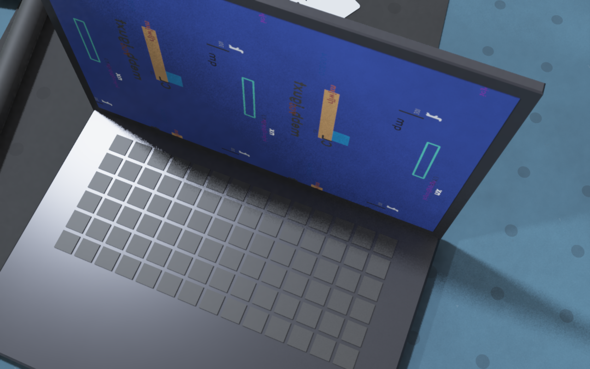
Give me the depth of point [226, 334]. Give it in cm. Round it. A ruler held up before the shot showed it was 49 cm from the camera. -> 49 cm
